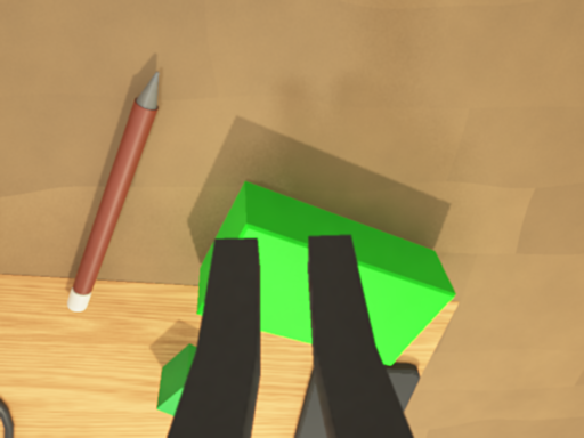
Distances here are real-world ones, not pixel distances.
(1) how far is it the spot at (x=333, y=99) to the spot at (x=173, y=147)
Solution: 6.9 cm
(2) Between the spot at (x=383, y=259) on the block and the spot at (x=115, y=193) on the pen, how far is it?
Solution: 11.9 cm
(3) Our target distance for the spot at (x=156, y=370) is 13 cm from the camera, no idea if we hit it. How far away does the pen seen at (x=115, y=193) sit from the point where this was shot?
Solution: 21 cm
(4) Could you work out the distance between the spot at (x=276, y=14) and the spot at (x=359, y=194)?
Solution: 8.9 cm
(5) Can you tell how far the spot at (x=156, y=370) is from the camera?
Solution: 29.5 cm
